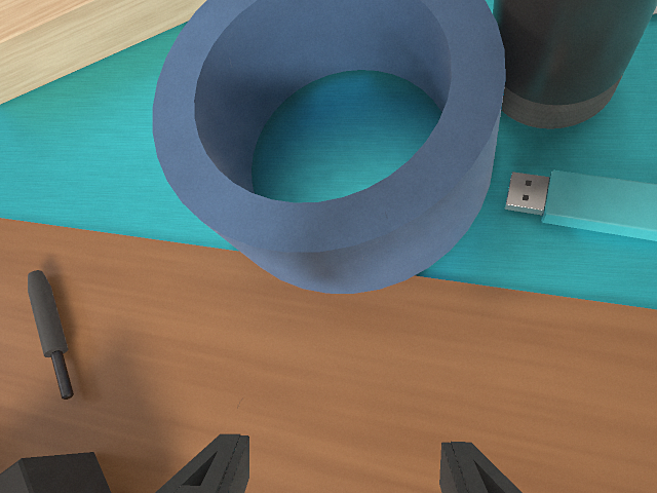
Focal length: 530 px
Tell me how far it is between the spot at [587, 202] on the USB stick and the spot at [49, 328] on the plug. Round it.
Roughly 19 cm
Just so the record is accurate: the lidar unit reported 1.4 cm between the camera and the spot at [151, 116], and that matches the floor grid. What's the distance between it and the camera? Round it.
That 1.4 cm doesn't fit this picture. I'd estimate 23 cm.
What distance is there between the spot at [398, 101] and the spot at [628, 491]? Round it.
Roughly 15 cm
